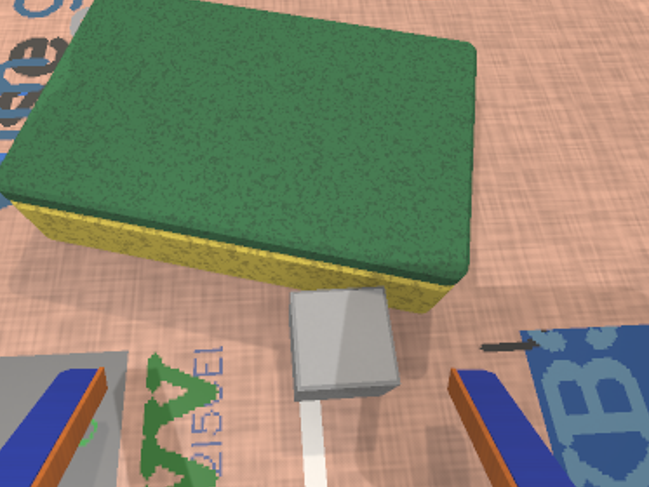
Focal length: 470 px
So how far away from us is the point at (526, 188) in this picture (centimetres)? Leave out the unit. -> 13.1
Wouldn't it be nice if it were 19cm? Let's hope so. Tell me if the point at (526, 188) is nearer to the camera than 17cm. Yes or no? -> yes
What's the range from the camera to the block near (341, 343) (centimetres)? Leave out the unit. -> 9
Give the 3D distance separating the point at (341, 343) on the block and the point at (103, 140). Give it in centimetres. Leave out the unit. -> 6.5
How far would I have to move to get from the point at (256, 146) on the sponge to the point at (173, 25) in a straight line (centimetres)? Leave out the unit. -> 4.2
